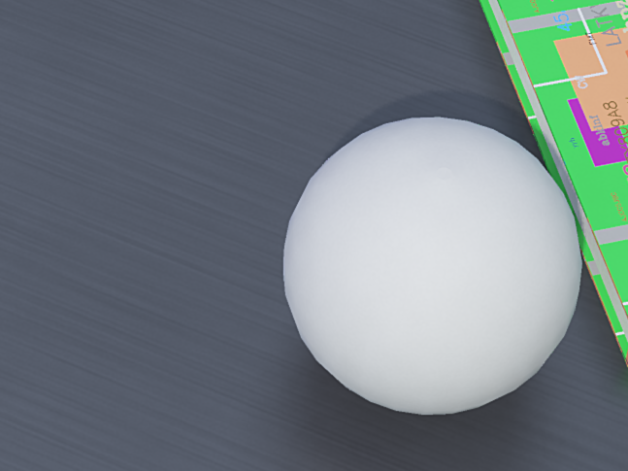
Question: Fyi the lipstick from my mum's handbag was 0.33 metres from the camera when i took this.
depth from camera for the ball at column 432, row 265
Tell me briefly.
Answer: Maybe 0.59 metres.

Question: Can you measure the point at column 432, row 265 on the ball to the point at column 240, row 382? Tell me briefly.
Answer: About 0.073 metres apart.

